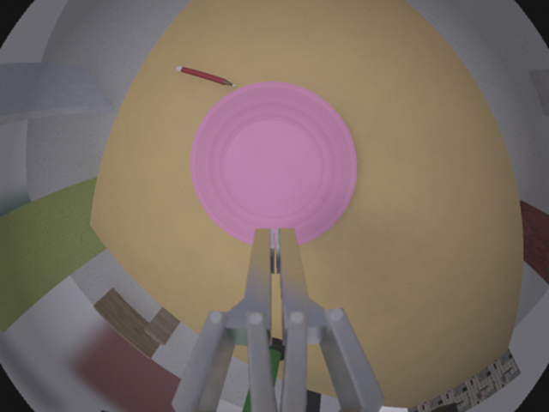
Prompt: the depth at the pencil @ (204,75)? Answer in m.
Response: 0.203

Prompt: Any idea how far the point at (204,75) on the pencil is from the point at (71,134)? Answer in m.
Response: 2.15

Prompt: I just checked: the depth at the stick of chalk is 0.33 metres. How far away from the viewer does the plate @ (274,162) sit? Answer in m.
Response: 0.232

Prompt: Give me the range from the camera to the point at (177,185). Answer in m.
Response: 0.271

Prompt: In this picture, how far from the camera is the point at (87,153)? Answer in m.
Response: 1.103

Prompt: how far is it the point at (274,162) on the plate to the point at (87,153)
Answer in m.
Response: 1.881

